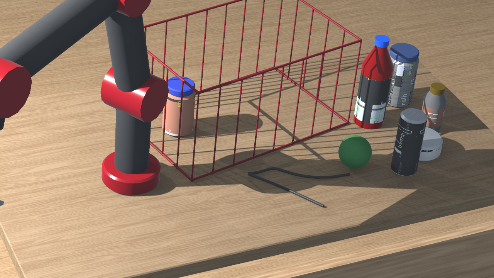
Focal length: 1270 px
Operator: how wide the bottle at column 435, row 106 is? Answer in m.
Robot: 0.05
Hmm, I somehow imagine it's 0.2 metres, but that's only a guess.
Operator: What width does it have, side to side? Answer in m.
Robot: 0.05
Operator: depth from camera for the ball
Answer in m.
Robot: 2.49
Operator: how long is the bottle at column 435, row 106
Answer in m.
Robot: 0.1
